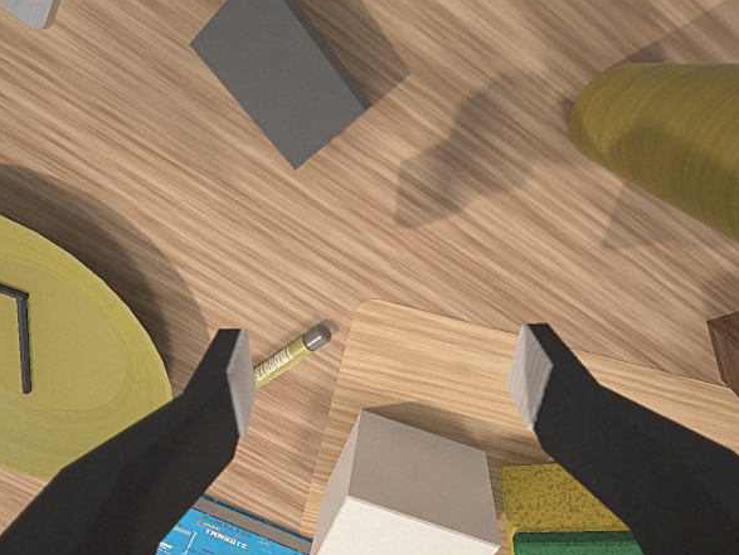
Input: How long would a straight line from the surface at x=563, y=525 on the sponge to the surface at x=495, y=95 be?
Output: Taking depth into account, the surface at x=563, y=525 on the sponge and the surface at x=495, y=95 are 17.9 cm apart.
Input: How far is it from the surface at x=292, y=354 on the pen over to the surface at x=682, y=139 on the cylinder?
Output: Measured point to point, the surface at x=292, y=354 on the pen and the surface at x=682, y=139 on the cylinder are 15.5 cm apart.
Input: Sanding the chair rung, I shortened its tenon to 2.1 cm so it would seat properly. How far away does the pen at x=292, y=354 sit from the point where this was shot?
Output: Seen from the camera, the pen at x=292, y=354 lies at a depth of 18.6 cm.
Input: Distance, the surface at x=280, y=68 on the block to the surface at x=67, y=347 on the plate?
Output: Straight-line distance, the surface at x=280, y=68 on the block to the surface at x=67, y=347 on the plate: 18.1 cm.
